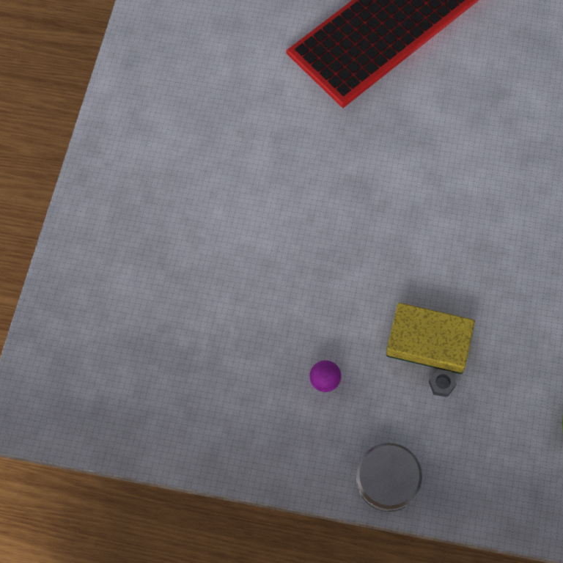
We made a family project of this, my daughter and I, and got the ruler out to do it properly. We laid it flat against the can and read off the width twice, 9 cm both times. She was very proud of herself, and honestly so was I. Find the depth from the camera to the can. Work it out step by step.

Actual size ≈ 9.0 cm (from the question)
Opposite edges: (356, 477), (421, 477)
Size in pixels = 421 − 356 = 65 px
Focal length ≈ 1000 px
Distance from the camera = focal length × actual size / size in pixels = 1000 × 9.0 / 65 = 138.5 cm
